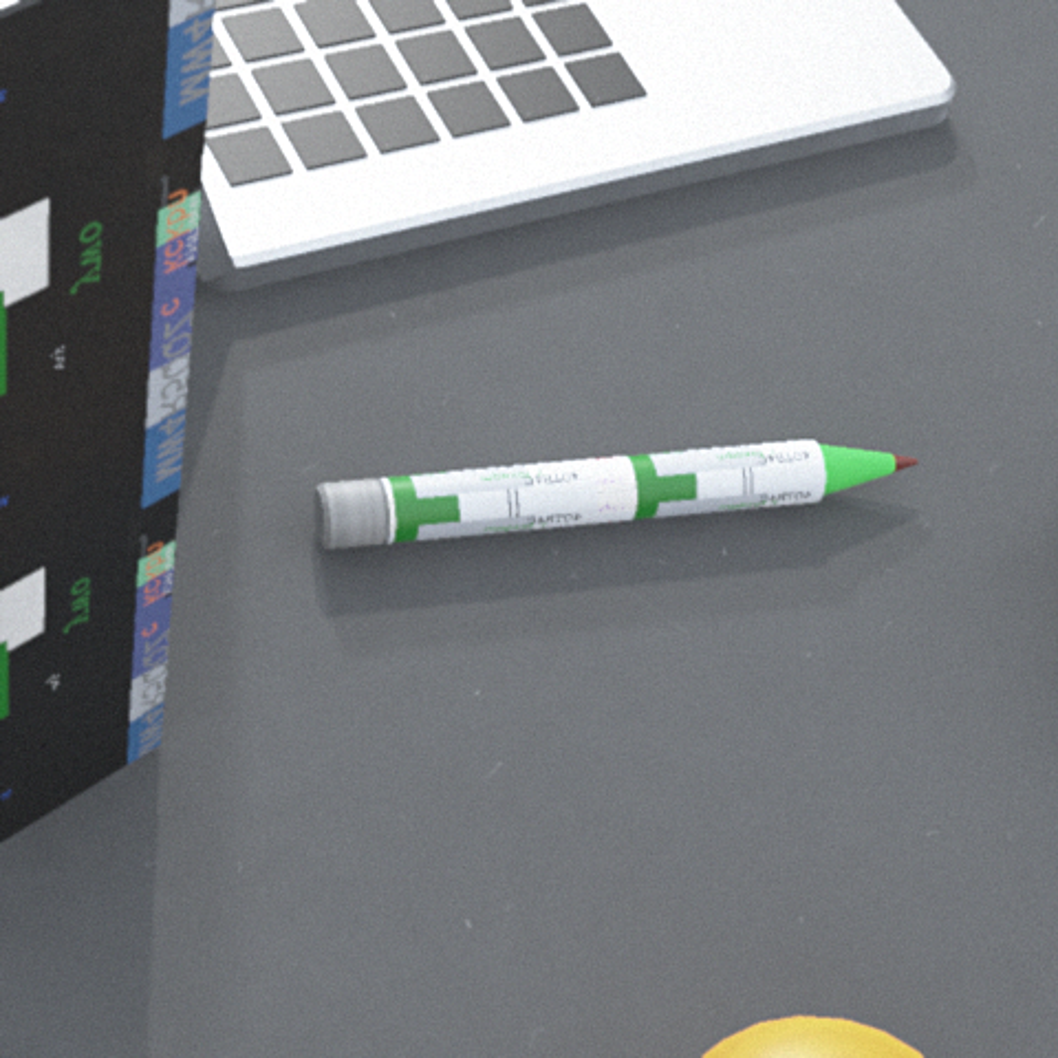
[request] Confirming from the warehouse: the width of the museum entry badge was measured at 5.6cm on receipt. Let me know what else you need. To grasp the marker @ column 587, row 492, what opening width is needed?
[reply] 1.3cm.
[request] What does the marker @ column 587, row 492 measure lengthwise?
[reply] 14cm.
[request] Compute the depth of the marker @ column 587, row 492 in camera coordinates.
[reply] 57.8cm.
